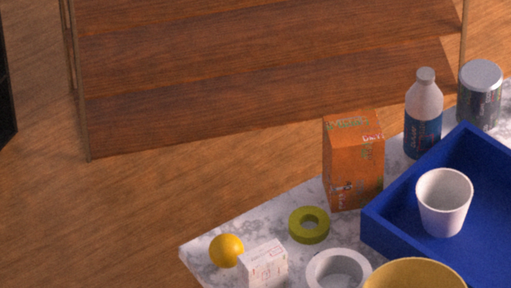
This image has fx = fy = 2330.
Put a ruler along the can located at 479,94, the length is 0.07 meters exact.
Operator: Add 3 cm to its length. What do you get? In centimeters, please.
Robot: 10 cm
